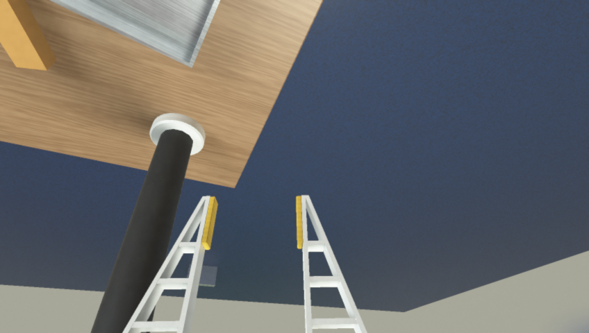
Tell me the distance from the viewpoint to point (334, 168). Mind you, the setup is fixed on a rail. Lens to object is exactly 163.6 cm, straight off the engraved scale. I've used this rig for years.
163.6 cm
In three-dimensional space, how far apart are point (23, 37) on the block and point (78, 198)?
184.4 cm
